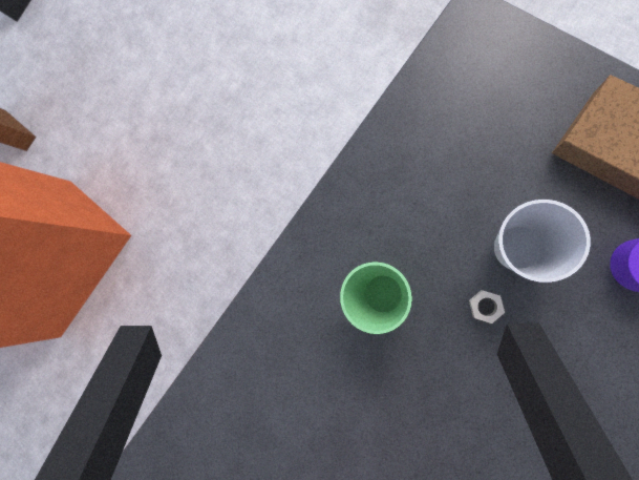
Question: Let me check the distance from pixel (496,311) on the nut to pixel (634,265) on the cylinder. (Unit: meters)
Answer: 0.135 m.

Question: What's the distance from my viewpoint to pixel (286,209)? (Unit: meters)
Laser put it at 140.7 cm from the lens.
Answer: 1.407 m.

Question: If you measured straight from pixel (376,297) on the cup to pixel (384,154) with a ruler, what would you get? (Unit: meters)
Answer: 0.178 m.

